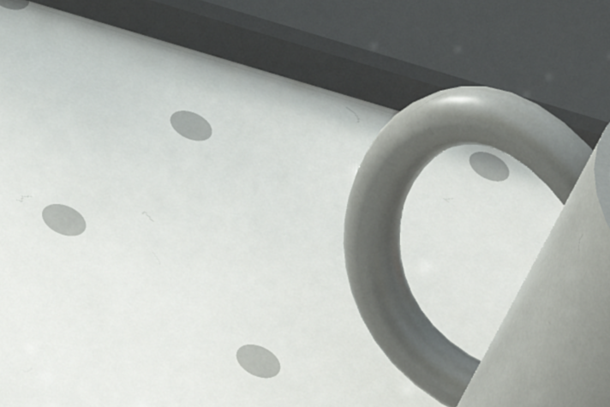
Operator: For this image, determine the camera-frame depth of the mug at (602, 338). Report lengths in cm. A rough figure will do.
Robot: ~68 centimetres.
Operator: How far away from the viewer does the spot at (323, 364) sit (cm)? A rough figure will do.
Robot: ~77 centimetres.
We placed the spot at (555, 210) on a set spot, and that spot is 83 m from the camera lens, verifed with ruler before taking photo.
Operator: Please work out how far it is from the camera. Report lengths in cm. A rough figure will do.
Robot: That 83 m doesn't fit this picture. I'd estimate 83 centimetres.
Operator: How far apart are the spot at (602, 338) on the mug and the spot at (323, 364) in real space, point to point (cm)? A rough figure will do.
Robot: ~10 centimetres.
